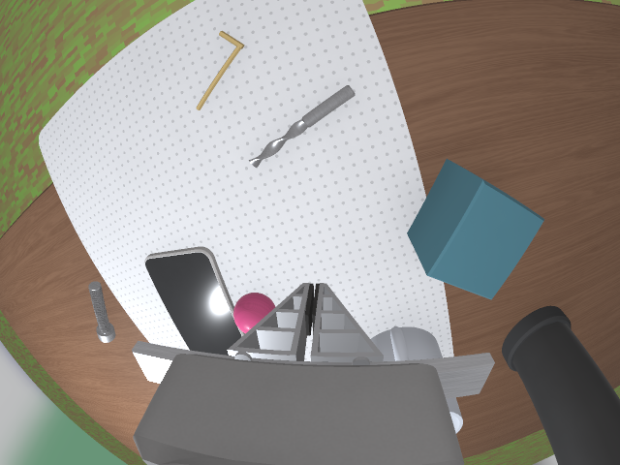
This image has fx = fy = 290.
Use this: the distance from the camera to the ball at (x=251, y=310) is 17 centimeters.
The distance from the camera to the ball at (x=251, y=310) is 17 centimeters.
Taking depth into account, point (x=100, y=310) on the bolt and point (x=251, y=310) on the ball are 15 centimeters apart.
